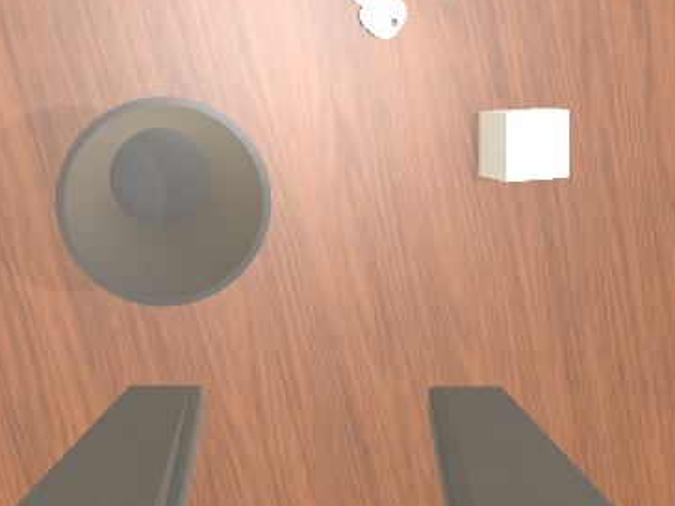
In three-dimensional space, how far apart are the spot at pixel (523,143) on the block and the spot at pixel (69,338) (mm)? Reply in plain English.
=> The 3D distance between the spot at pixel (523,143) on the block and the spot at pixel (69,338) comes to 249 millimeters.
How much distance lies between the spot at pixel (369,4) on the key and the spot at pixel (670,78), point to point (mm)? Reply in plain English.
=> Measured in 3D, the distance from the spot at pixel (369,4) on the key to the spot at pixel (670,78) is 183 millimeters.
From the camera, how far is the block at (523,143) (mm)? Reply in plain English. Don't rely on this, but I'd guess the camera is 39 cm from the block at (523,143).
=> The distance from the camera to the block at (523,143) is 389 millimeters.
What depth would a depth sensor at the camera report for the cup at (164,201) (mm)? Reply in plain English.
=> The depth at the cup at (164,201) is 381 millimeters.
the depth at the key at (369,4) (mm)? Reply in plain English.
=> The key at (369,4) sits 388 millimeters from the camera.
